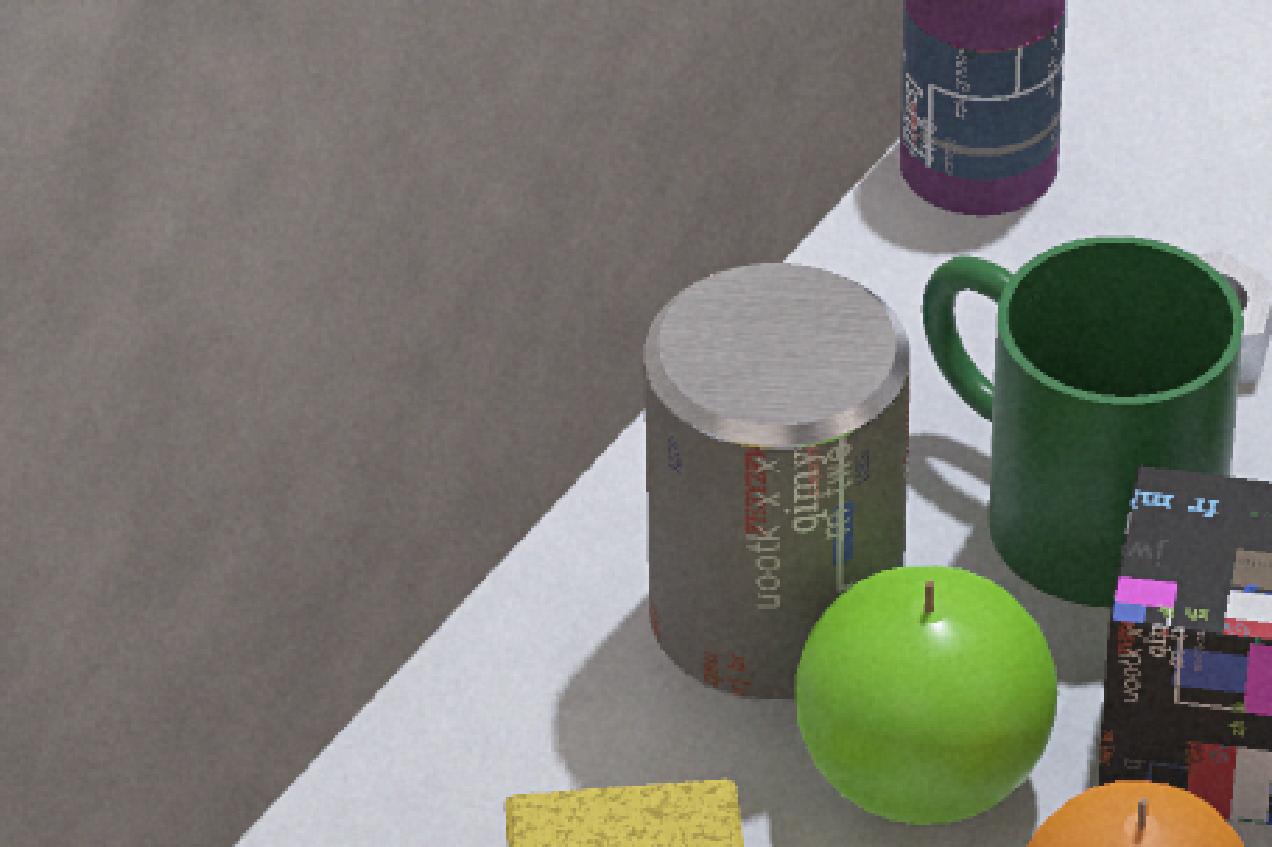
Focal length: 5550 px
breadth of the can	0.07 m
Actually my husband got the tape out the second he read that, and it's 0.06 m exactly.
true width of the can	0.06 m
